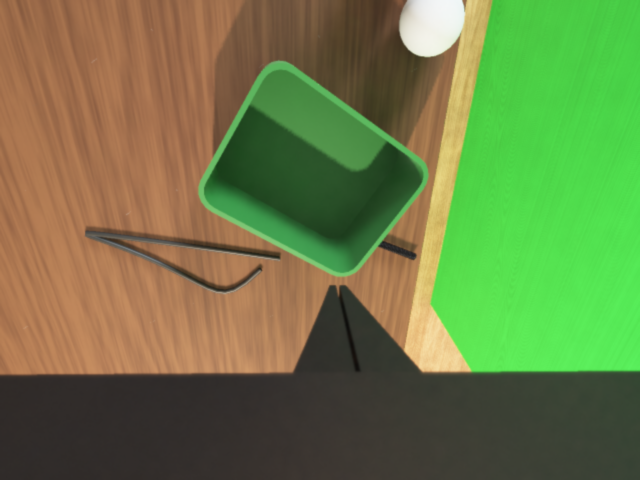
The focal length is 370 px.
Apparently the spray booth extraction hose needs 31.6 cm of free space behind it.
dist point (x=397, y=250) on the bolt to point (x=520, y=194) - 52.5 cm
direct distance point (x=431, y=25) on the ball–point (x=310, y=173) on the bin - 18.2 cm
